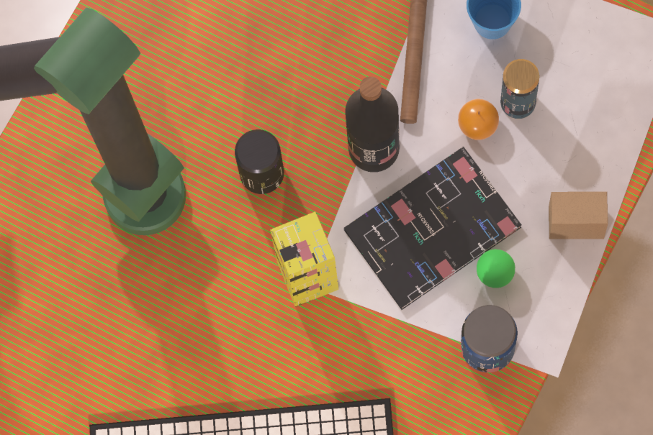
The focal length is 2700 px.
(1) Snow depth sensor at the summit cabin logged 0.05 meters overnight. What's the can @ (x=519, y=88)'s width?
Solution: roughly 0.05 meters
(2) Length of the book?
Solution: 0.22 meters, roughly.
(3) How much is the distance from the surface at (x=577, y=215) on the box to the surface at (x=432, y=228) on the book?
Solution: 0.22 meters or so.
